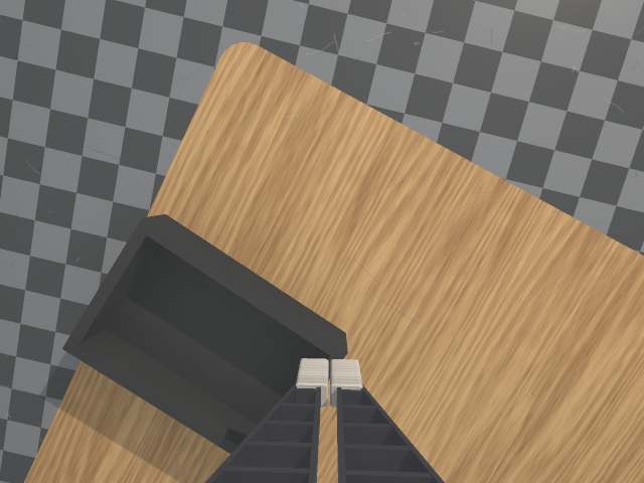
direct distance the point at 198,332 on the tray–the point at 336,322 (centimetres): 7.2
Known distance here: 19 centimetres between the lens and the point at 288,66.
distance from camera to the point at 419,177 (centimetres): 19.6
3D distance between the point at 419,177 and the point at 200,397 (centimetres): 15.8
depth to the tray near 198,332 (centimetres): 20.6
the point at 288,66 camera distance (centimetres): 19
